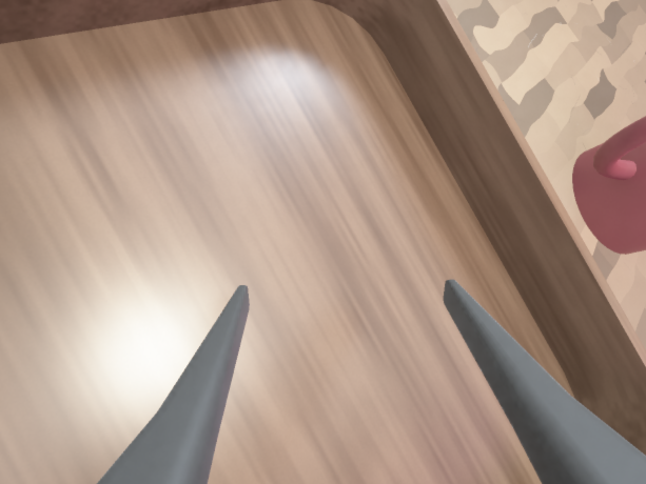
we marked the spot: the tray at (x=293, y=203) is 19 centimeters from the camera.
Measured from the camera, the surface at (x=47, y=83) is 16 centimeters away.
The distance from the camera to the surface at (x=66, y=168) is 15 centimeters.
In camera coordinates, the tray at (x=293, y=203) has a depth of 19 centimeters.
